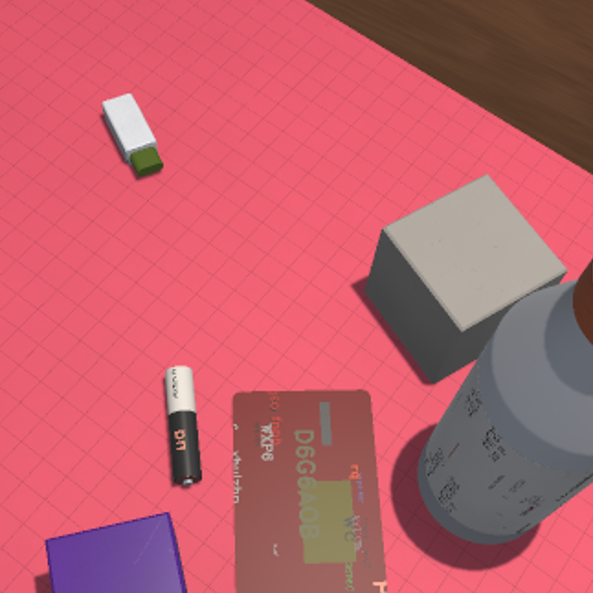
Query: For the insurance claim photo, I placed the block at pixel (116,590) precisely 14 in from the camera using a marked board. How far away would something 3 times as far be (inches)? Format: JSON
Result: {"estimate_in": 42}
